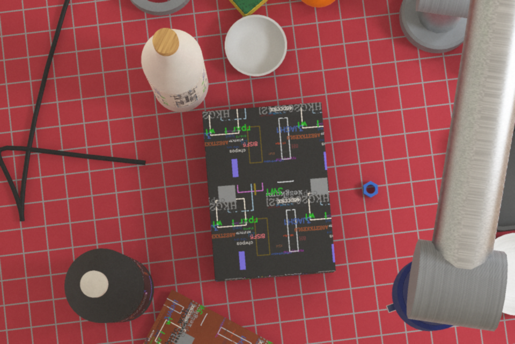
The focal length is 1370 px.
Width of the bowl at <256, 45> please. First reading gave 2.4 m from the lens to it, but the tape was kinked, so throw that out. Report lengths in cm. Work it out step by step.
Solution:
Depth ≈ 186.7 cm
Edges: (225, 45), (286, 45)
Size in pixels = 286 − 225 = 61 px
Real size = depth × size in pixels ÷ focal length = 186.7 × 61 ÷ 1370 = 8.3 cm
